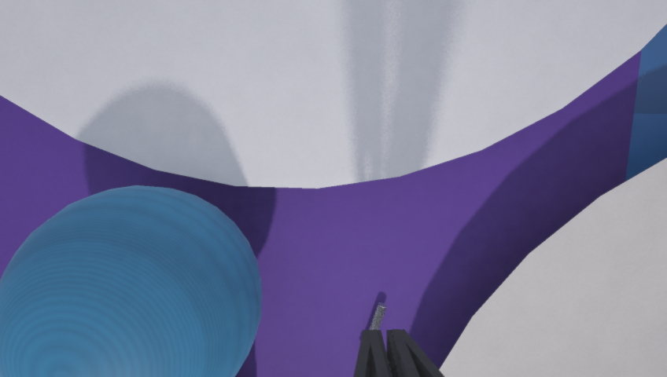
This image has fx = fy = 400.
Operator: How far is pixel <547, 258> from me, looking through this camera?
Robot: 101 millimetres
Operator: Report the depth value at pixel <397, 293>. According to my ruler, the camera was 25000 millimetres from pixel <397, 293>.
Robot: About 125 millimetres, going by the photo. Is 25000 millimetres a typo?
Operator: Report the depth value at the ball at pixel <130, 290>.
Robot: 72 millimetres
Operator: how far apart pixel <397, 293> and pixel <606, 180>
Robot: 70 millimetres
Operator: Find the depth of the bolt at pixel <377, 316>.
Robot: 123 millimetres
